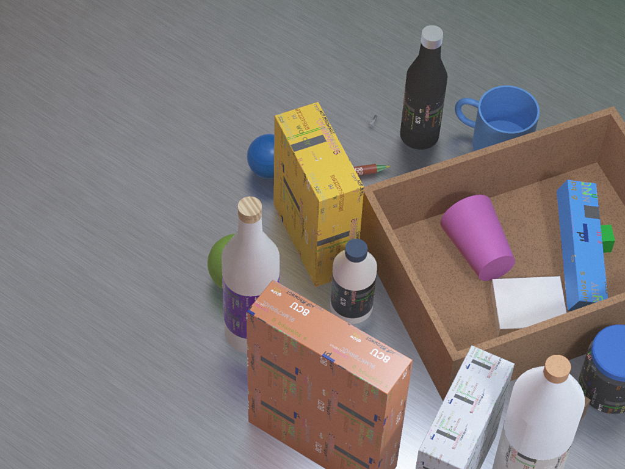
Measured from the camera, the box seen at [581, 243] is 2.29m away.
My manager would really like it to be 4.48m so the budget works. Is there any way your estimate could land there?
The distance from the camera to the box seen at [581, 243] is 2.29m.
